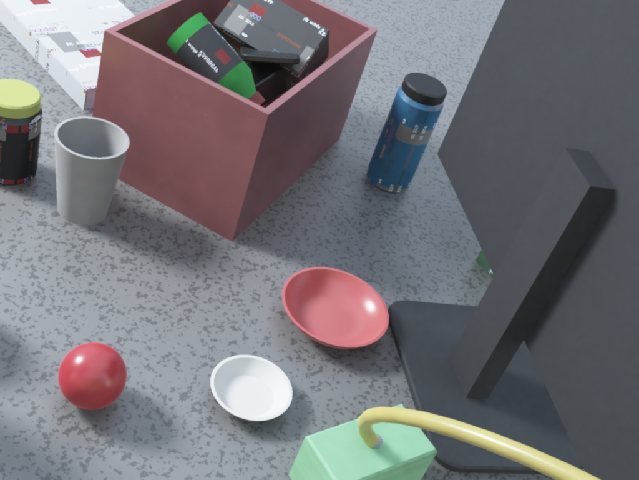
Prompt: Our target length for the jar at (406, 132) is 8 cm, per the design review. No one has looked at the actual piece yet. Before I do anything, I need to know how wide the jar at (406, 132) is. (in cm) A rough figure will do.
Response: Approximately 6 cm.

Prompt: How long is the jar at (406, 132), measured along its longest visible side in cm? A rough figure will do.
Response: Roughly 16 cm.

